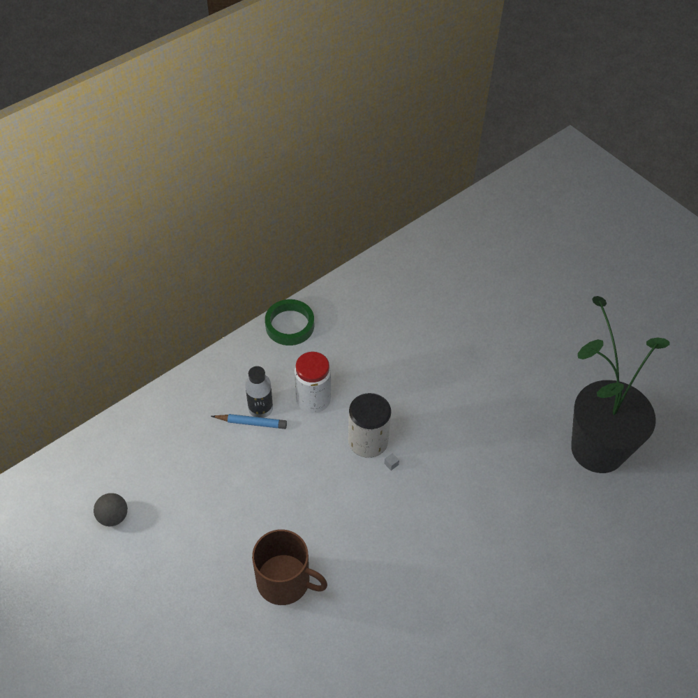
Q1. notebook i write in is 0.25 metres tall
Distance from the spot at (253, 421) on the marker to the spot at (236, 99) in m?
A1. Around 0.64 metres.

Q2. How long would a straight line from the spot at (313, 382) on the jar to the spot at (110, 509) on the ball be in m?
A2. Around 0.41 metres.

